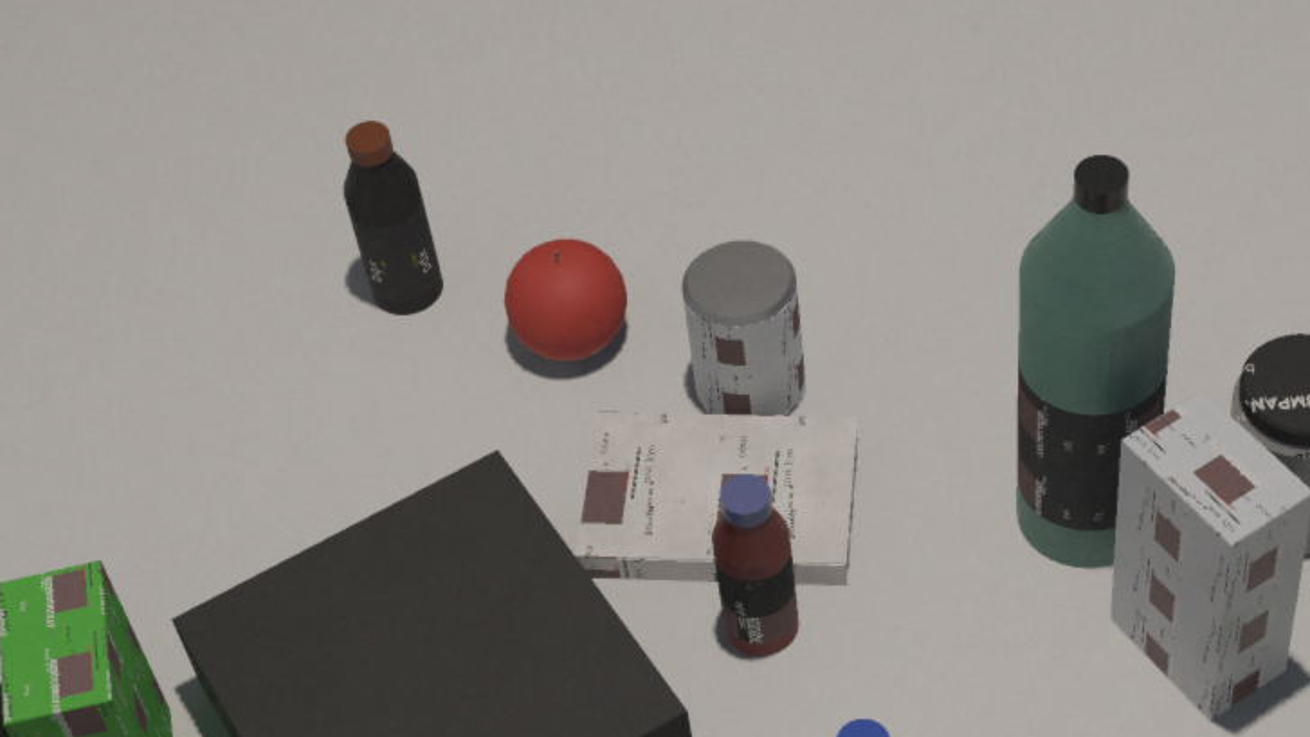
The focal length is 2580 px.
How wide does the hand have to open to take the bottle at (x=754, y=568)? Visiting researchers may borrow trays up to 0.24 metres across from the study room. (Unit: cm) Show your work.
Distance from the camera ≈ 153.9 cm
Opposite edges: (717, 569), (792, 560)
Size in pixels = √((792 - 717)² + (569 - 560)²) = 76 px
Actual size = distance from the camera × size in pixels / focal length = 153.9 × 76 / 2580 = 4.5 cm
